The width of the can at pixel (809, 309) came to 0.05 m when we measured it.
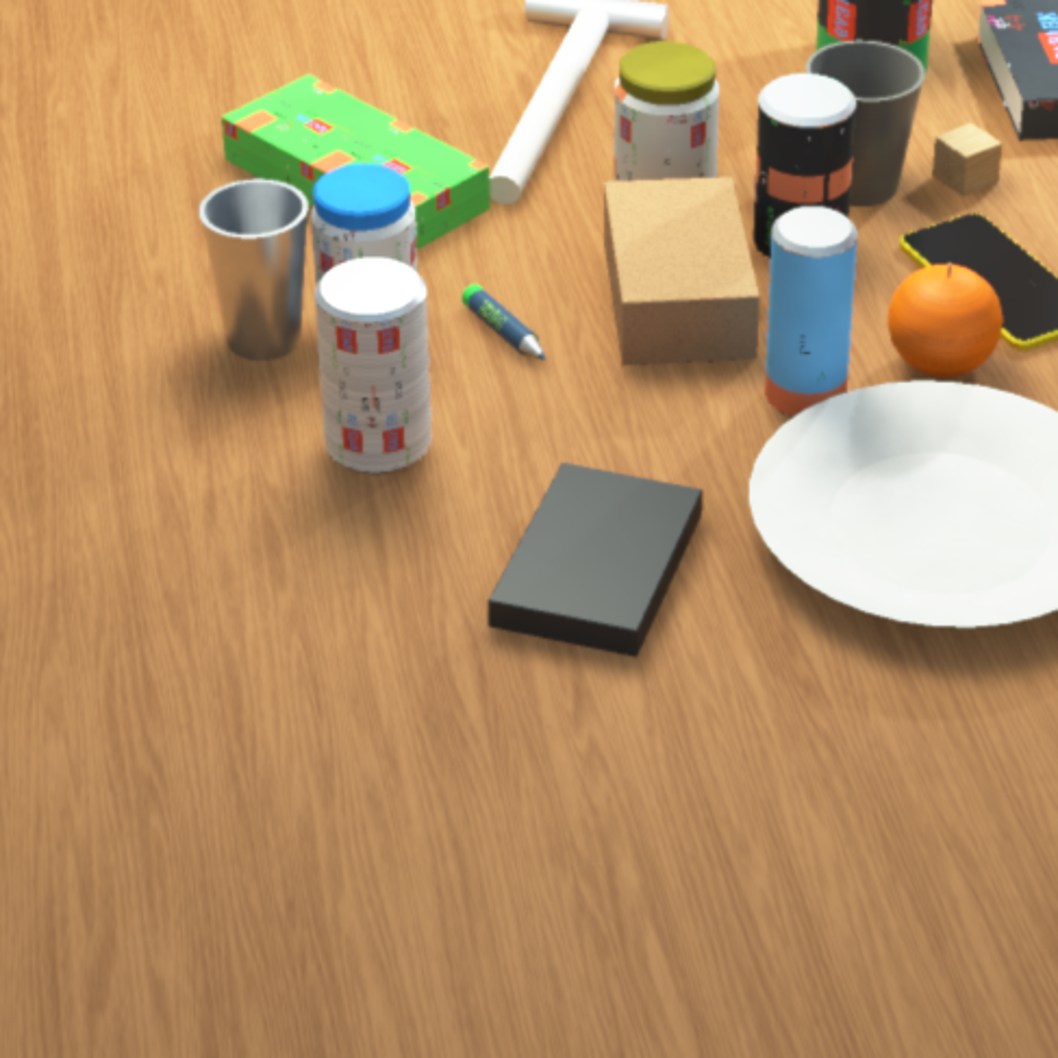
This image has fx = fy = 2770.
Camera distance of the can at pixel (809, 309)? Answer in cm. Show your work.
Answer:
Actual size ≈ 5.0 cm (your figure)
Opposite edges: (770, 310), (850, 314)
Size in pixels = √((850 − 770)² + (314 − 310)²) = 80 px
Distance from the camera = focal length × actual size ÷ size in pixels = 2770 × 5.0 ÷ 80 = 173.1 cm
